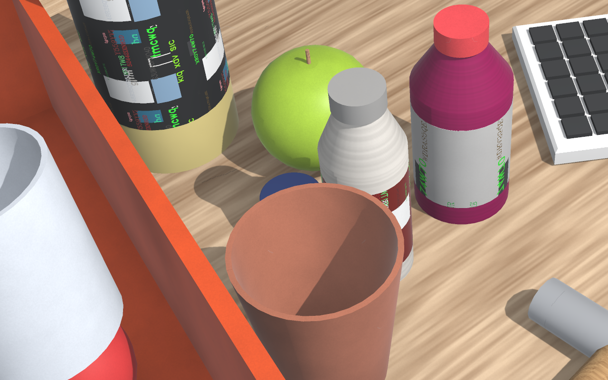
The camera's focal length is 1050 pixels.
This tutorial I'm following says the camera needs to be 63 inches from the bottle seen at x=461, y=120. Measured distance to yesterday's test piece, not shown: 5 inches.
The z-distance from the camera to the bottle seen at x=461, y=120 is 22.9 inches.
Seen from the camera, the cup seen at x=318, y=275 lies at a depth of 22.8 inches.
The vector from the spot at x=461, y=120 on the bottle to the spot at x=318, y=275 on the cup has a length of 4.6 inches.
